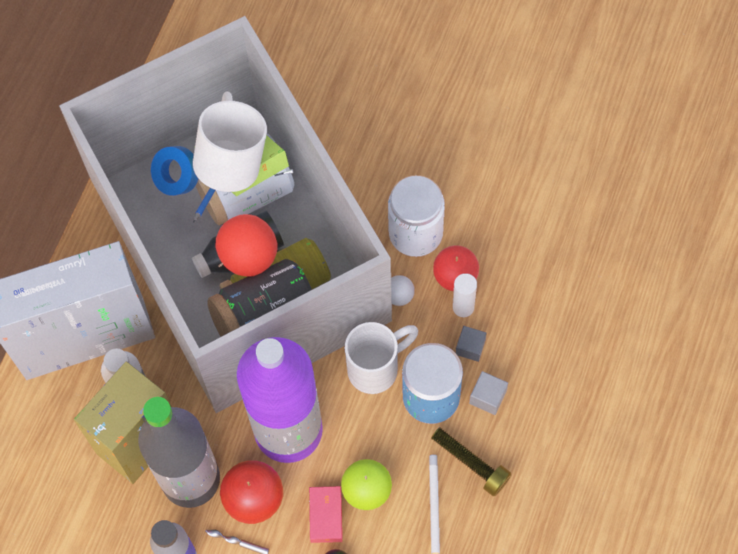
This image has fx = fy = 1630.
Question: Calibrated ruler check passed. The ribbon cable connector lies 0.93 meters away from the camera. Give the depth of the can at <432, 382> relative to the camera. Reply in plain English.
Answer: Estimated at 2 meters.

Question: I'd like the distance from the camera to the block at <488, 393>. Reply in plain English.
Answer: Looks like 2.07 meters.

